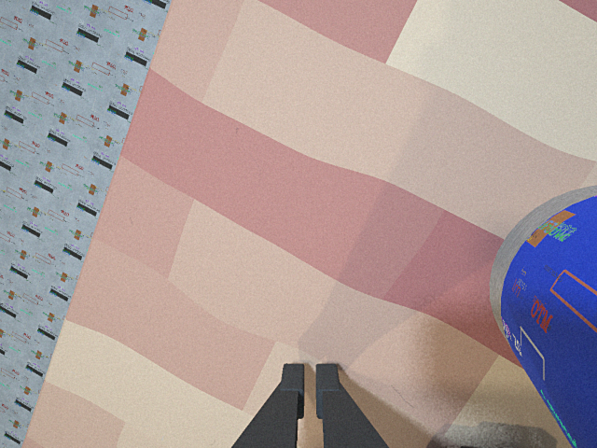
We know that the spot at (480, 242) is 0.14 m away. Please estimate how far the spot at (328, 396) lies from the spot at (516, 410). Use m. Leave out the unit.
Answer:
0.07
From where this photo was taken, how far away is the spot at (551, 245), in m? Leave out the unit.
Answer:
0.11
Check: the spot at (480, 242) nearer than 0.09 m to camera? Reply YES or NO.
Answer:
NO
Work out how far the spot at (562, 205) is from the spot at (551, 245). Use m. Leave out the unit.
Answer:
0.02
